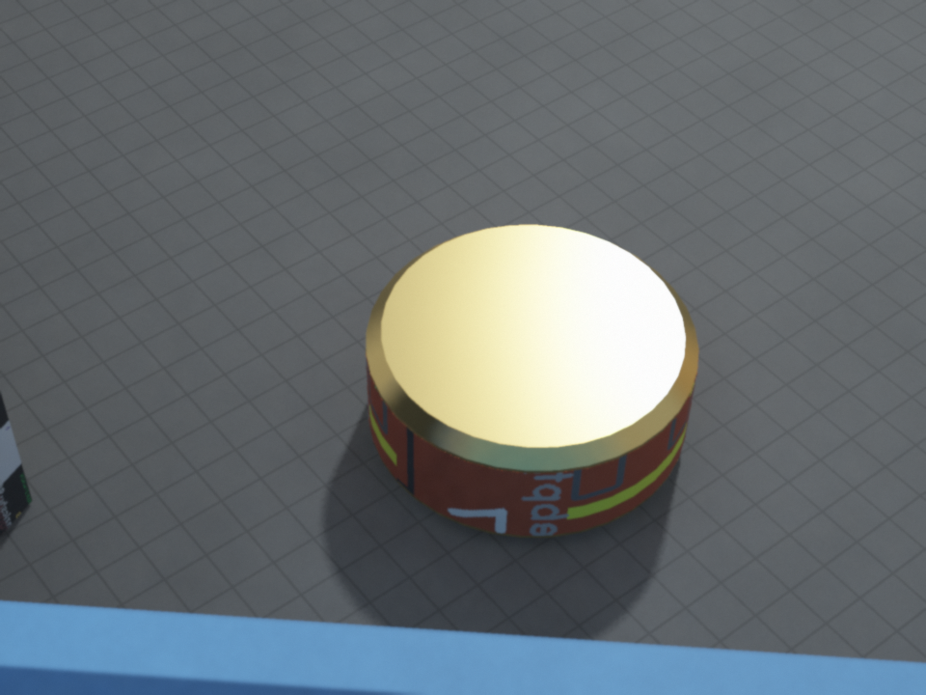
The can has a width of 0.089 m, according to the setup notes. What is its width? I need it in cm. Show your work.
Real size ≈ 8.9 cm (from the question)
Answer: 8.9 cm
